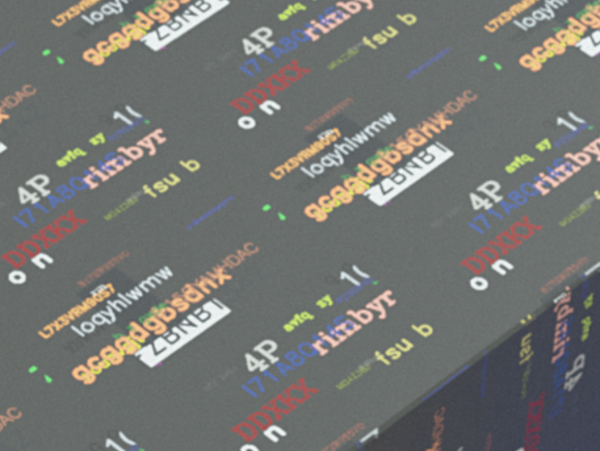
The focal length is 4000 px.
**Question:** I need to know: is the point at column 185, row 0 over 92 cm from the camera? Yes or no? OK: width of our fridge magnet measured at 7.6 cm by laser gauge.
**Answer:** No

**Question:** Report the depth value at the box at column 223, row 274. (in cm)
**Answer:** Estimated at 73.8 cm.

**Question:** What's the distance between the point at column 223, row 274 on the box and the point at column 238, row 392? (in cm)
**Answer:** Around 3 cm.

